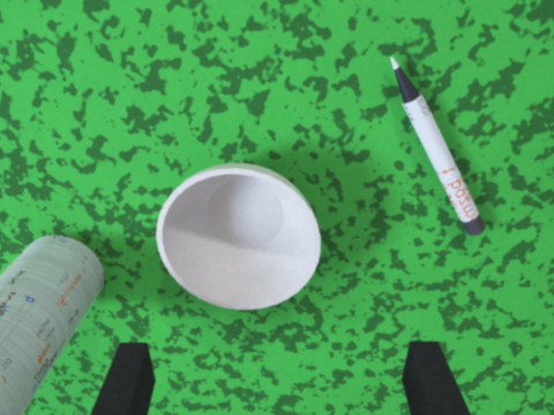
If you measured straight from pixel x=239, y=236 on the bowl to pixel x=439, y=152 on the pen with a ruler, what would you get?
approximately 12.3 centimeters

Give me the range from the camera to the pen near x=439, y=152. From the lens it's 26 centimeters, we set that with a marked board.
26 centimeters

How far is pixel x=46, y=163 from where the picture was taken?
approximately 29 centimeters

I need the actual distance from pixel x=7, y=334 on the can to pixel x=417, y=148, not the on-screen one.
approximately 23.1 centimeters

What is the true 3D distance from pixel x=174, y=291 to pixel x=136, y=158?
approximately 9.7 centimeters

